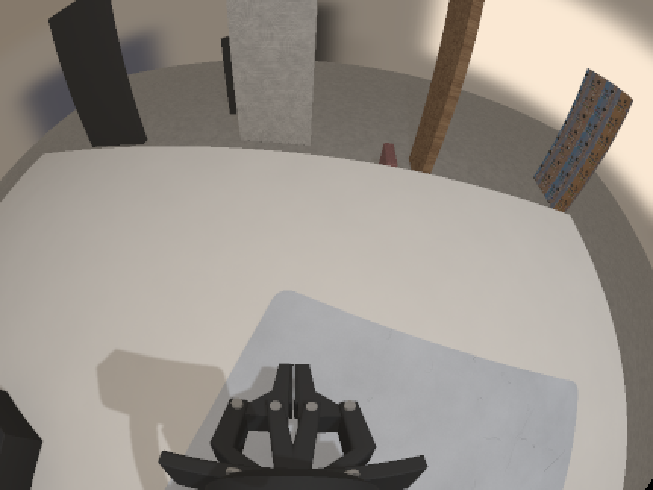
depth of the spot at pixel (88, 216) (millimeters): 188
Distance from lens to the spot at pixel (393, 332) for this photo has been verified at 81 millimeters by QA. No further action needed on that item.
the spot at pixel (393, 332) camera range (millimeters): 81
